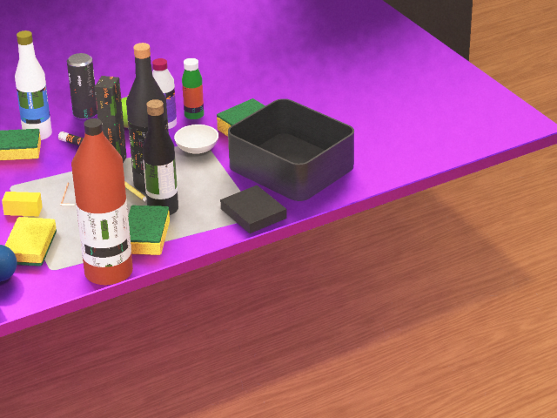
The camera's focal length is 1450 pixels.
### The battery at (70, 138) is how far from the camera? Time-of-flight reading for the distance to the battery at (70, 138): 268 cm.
268 cm

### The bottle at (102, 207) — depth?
225 cm

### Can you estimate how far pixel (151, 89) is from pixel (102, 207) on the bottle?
29 cm

